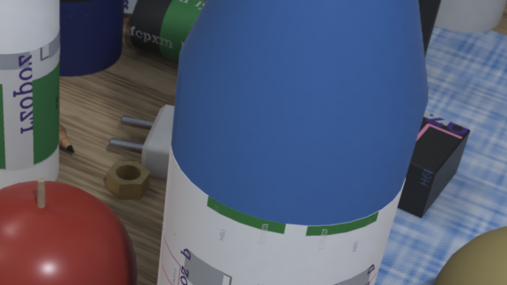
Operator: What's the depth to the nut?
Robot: About 400 millimeters
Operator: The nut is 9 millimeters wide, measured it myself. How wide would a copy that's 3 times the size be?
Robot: 27 millimeters
